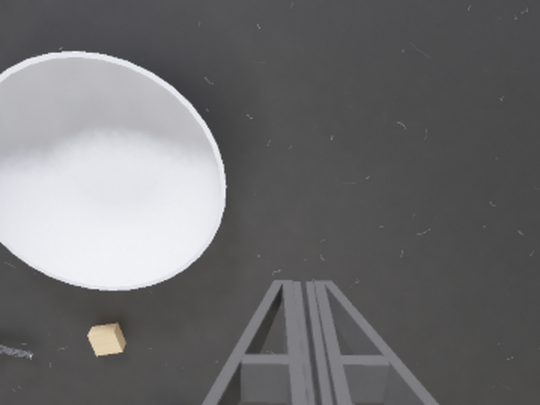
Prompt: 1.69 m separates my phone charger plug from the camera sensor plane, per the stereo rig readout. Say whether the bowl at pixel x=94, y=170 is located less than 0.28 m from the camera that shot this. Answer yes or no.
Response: no

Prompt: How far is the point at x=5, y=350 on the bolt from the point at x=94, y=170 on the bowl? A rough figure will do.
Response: 0.18 m

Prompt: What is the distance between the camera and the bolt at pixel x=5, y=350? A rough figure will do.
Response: 0.42 m

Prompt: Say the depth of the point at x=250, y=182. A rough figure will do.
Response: 0.36 m

